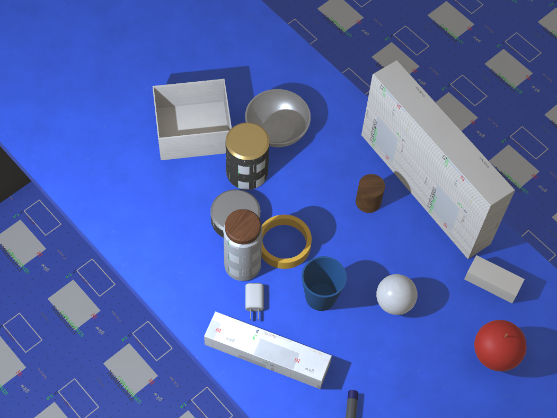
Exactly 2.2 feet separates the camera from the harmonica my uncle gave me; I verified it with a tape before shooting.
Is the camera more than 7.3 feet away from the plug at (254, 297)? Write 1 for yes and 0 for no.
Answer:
0
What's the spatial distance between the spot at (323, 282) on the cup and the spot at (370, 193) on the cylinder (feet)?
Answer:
0.6 feet.
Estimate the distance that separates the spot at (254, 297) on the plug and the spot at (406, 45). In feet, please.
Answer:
4.5 feet.
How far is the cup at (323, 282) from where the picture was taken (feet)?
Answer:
6.1 feet.
